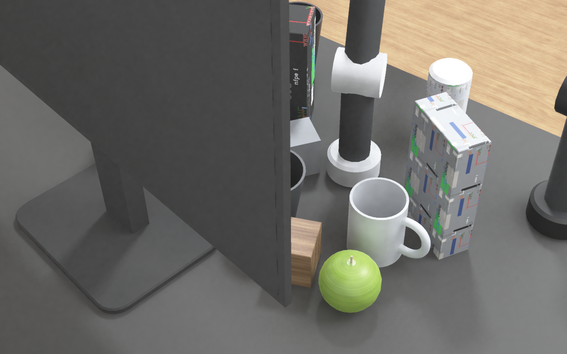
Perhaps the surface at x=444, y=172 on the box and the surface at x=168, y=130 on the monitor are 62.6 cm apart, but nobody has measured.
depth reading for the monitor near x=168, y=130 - 76.3 cm
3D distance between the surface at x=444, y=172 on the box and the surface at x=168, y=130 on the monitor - 31.7 cm
